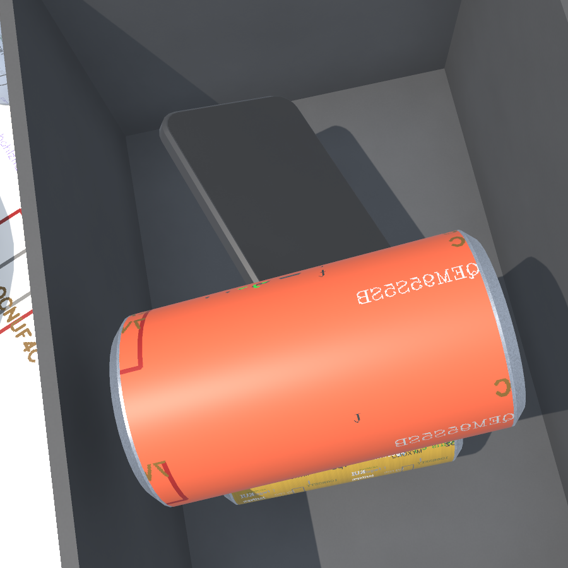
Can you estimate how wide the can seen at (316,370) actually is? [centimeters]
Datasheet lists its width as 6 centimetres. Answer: 6 centimetres.
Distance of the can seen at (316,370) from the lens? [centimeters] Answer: Roughly 21 centimetres.
